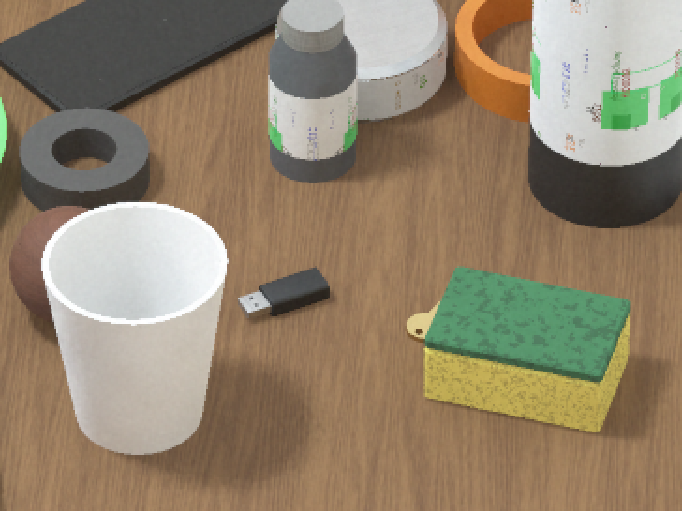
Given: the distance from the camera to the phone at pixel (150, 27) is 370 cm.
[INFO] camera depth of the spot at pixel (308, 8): 354 cm.
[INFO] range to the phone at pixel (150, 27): 370 cm.
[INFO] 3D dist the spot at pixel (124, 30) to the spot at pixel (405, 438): 44 cm.
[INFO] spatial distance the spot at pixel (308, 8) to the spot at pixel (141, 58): 18 cm.
